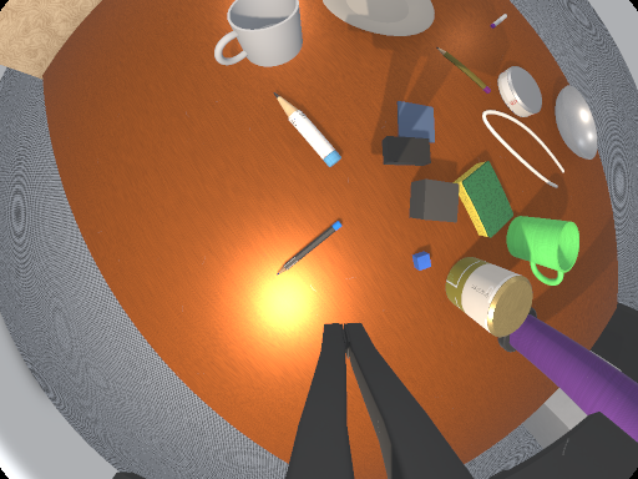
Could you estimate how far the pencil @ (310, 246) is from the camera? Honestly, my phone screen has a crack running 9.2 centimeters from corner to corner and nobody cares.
29.3 centimeters
